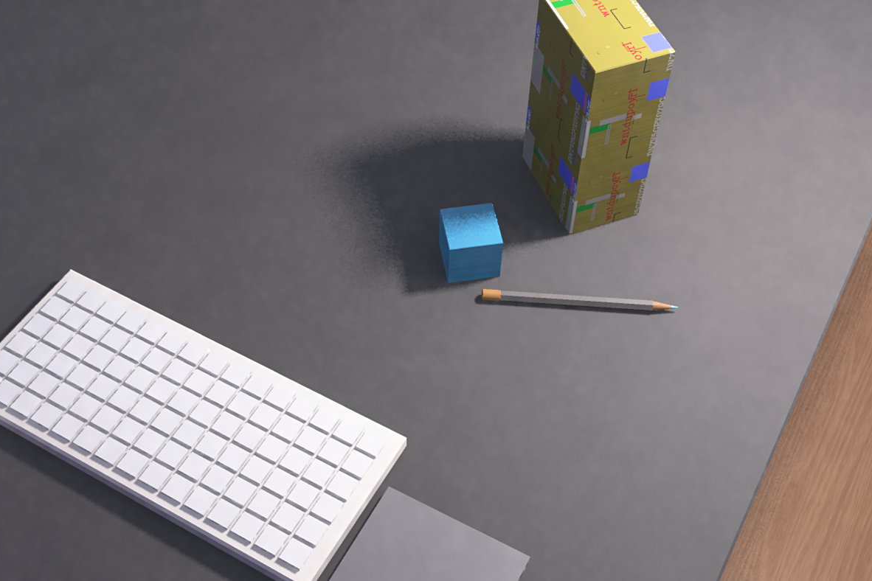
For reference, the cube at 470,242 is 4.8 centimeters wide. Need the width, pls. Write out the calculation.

Real span = 4.8 cm, as given
Answer: 4.8 cm
